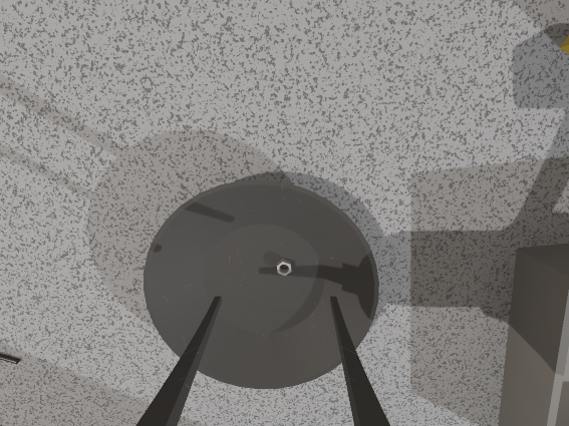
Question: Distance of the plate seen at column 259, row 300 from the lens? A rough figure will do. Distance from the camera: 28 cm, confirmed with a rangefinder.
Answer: 28 cm.

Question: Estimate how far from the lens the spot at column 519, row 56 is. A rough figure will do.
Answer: 22 cm.

